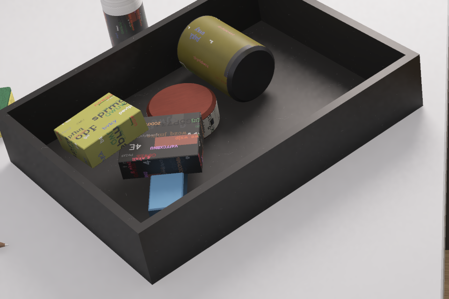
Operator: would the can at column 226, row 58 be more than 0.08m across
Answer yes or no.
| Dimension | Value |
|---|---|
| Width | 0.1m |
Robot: yes
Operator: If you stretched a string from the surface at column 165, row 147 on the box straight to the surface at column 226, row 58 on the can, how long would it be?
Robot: 0.21m
